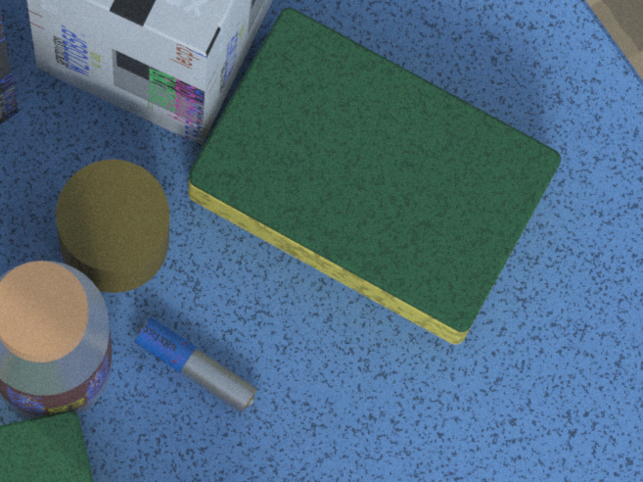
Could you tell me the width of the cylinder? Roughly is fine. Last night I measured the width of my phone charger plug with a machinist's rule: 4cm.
around 4cm
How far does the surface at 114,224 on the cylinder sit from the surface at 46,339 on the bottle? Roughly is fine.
around 8cm
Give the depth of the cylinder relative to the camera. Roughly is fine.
around 112cm
